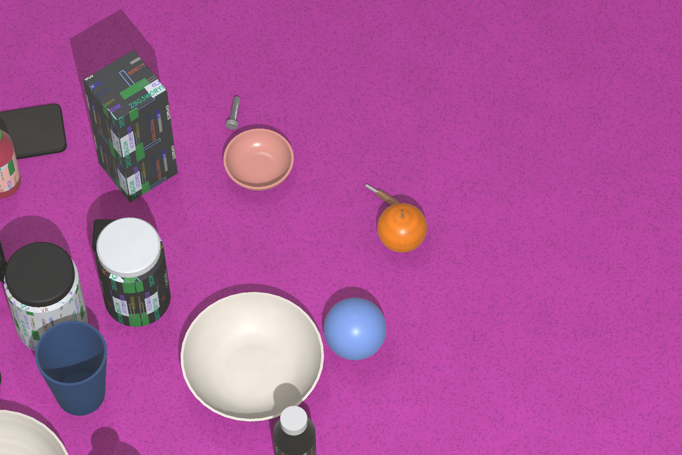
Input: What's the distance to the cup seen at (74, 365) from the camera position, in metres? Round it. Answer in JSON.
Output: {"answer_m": 2.7}
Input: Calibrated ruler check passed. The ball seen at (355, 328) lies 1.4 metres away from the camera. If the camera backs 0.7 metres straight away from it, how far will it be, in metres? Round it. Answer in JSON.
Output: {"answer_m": 2.1}
